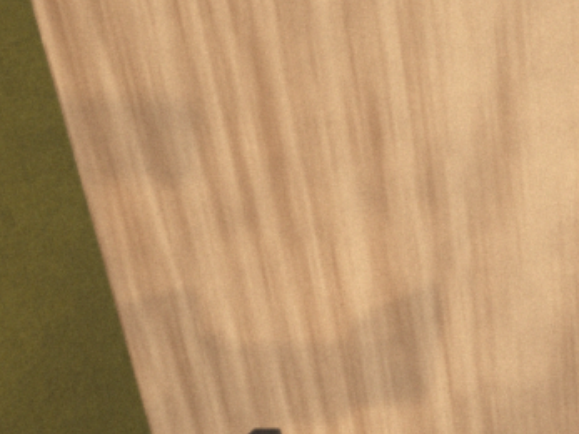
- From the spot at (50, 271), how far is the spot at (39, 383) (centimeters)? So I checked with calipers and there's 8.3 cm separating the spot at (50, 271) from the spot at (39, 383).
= 8.3
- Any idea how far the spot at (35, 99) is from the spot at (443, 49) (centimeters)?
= 43
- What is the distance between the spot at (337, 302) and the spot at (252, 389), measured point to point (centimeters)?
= 5
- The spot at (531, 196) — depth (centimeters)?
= 26.9
